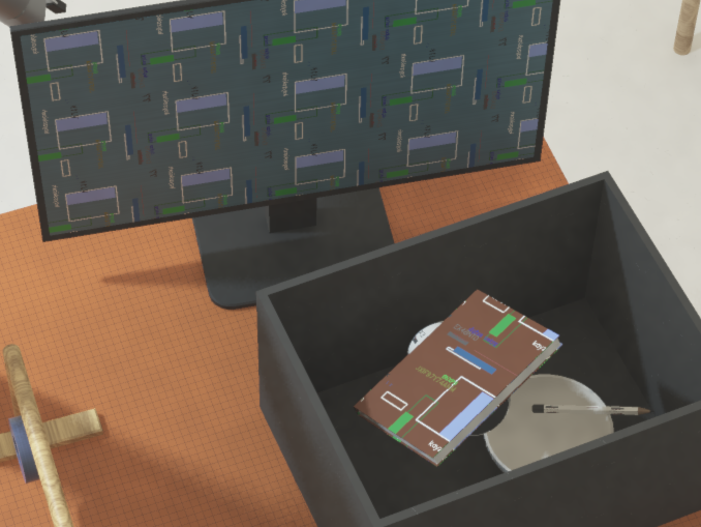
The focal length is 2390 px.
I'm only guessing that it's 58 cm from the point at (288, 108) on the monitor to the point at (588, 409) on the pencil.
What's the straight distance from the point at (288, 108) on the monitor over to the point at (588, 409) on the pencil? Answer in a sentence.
That's roughly 45 cm.
